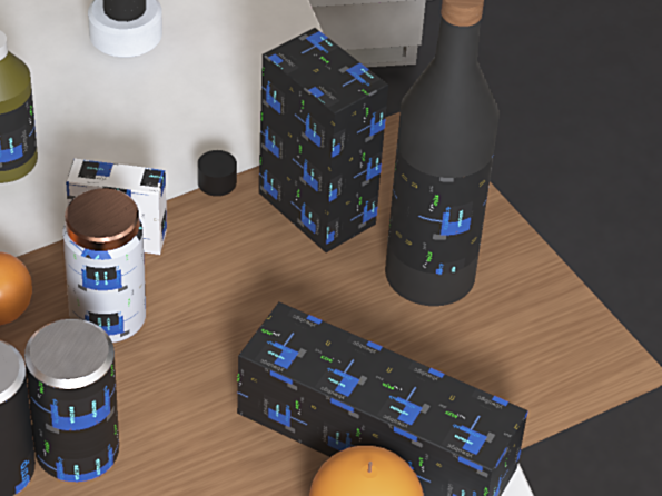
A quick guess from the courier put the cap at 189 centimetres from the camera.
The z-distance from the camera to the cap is 163 centimetres.
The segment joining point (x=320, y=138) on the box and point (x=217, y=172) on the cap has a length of 15 centimetres.
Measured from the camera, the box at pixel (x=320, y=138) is 151 centimetres away.
